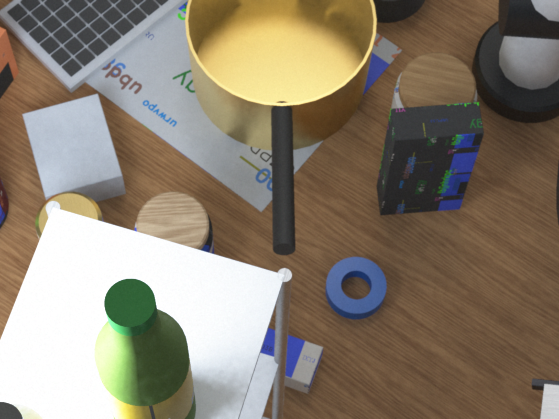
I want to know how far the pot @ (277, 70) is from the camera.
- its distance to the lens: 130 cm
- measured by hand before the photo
130 cm.
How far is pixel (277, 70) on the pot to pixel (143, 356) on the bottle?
Around 62.2 cm.
